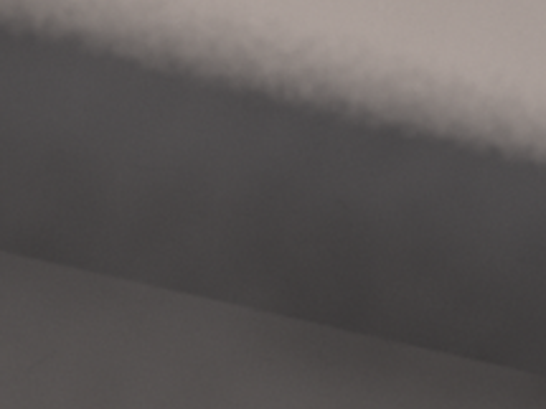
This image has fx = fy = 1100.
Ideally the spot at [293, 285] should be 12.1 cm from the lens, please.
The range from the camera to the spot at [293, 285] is 15.7 cm.
